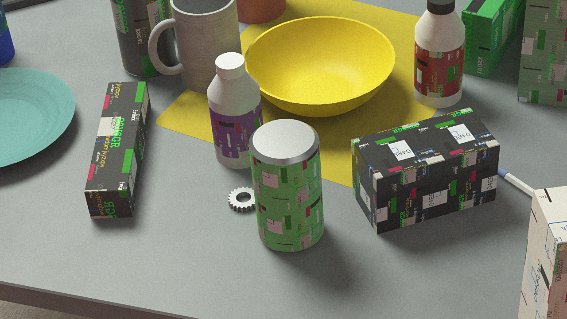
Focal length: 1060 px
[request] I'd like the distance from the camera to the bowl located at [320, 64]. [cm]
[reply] 126.6 cm
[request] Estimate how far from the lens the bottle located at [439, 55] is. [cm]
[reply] 115.3 cm
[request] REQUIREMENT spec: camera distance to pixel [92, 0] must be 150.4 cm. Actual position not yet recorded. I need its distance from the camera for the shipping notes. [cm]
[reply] 142.4 cm
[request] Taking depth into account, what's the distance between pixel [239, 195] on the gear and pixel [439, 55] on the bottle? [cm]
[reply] 26.6 cm
